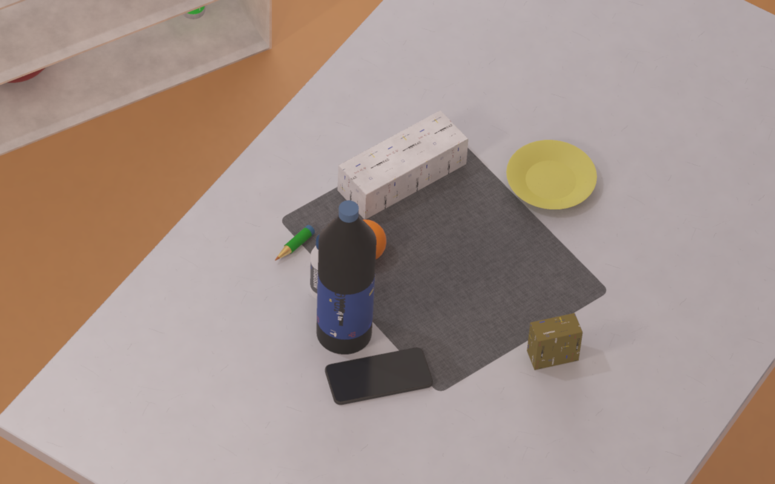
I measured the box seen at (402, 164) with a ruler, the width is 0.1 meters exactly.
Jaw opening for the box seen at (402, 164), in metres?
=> 0.1 meters
